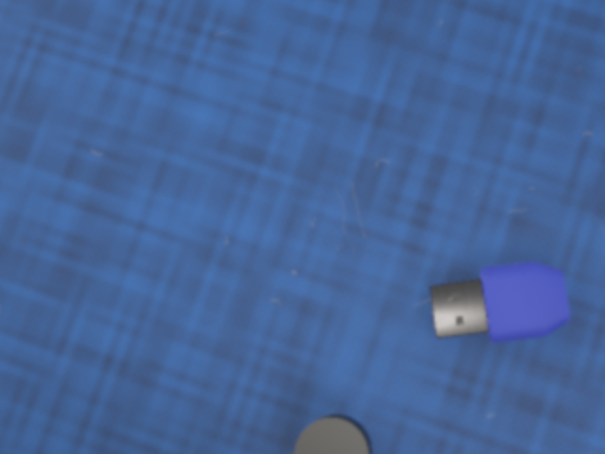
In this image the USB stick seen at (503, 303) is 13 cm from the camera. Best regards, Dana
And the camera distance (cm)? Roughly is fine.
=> 13 cm
